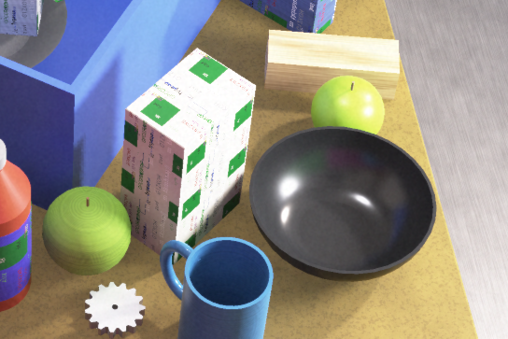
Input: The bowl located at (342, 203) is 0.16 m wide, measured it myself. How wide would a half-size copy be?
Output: 0.08 m
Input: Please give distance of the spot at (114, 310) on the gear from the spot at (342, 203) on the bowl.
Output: ~0.24 m
